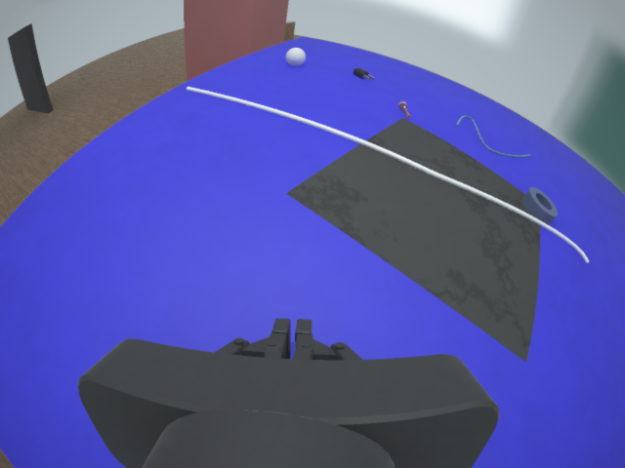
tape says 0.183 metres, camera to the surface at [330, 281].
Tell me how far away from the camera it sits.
In camera coordinates, the surface at [330, 281] has a depth of 0.183 metres.
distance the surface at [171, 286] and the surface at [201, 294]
Measured point to point, the surface at [171, 286] and the surface at [201, 294] are 0.023 metres apart.
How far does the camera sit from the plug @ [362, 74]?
The depth at the plug @ [362, 74] is 0.467 metres.
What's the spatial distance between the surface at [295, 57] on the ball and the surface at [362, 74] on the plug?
Taking depth into account, the surface at [295, 57] on the ball and the surface at [362, 74] on the plug are 0.135 metres apart.
